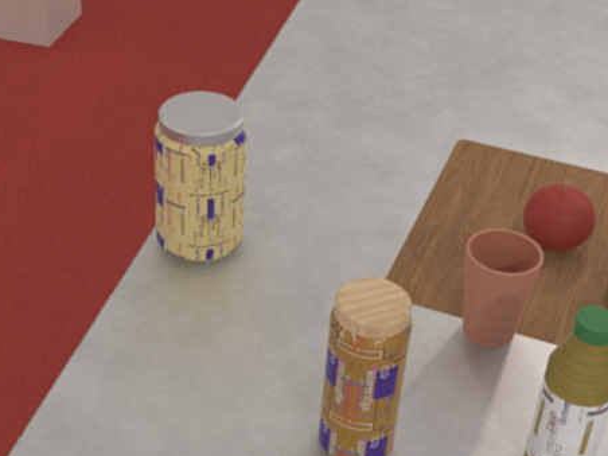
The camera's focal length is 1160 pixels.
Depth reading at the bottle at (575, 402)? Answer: 86.3cm
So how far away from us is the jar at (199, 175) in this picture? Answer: 105.4cm
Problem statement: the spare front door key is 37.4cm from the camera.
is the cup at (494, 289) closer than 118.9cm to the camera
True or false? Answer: True
